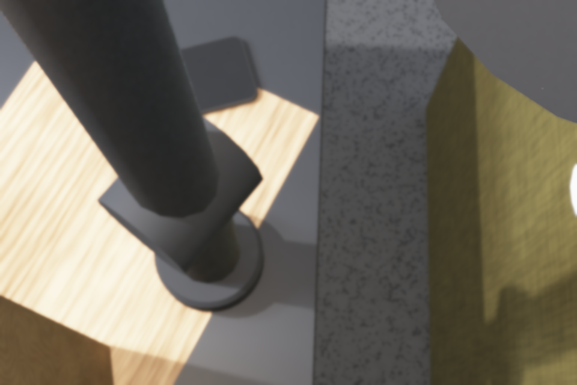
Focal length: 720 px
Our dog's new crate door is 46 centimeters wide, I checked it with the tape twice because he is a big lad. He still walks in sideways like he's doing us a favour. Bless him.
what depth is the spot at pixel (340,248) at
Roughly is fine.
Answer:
The depth is 134 centimeters.
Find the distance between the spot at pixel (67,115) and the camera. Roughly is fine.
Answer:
It's roughly 69 centimeters from the lens.
